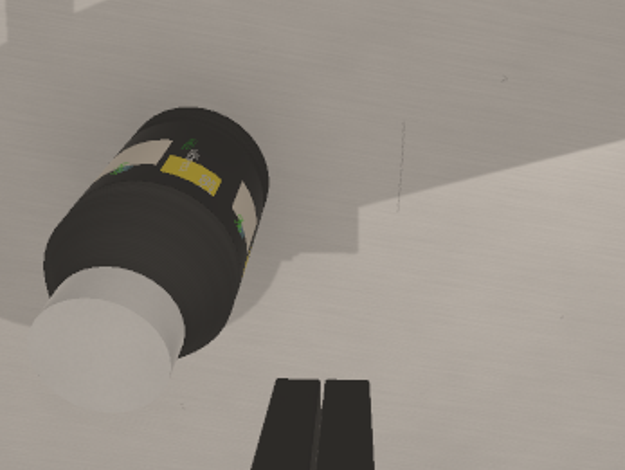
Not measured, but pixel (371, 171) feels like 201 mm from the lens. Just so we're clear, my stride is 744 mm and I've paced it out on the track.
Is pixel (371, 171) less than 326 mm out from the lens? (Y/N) Y.
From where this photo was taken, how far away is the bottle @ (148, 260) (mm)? ~164 mm.
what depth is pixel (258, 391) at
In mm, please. ~284 mm.
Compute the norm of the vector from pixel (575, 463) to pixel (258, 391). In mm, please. ~136 mm.
